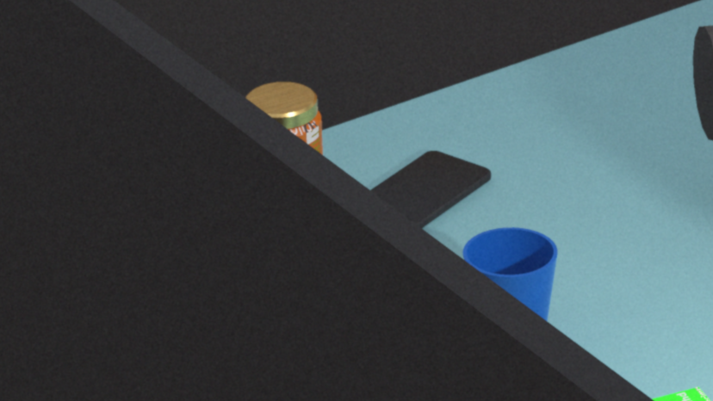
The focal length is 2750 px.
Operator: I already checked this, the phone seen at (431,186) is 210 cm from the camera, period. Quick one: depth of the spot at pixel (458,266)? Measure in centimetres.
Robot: 115 cm
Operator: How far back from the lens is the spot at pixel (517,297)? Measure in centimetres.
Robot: 187 cm
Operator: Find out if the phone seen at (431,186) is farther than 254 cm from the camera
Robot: no
